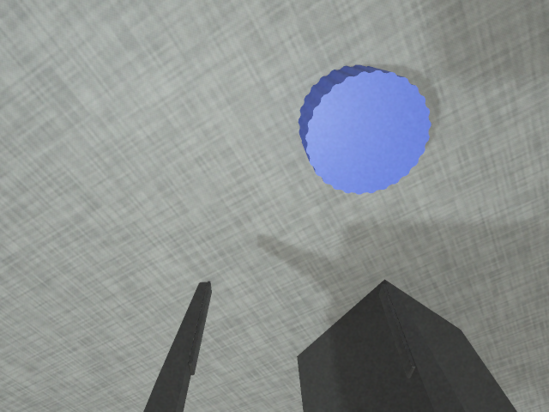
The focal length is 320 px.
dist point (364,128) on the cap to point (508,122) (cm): 7.7
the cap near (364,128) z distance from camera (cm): 11.6
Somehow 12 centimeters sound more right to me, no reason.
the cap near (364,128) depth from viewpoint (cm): 11.6
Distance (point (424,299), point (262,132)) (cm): 13.7
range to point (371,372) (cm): 15.5
